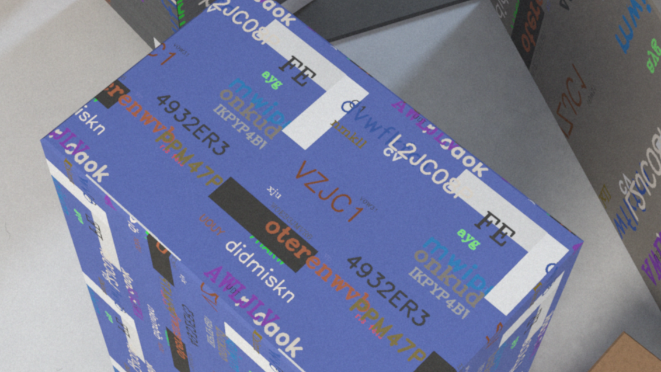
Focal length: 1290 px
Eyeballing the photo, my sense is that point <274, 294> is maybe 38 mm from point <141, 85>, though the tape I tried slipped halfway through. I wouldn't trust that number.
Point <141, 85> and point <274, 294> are 61 mm apart.
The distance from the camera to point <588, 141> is 479 mm.
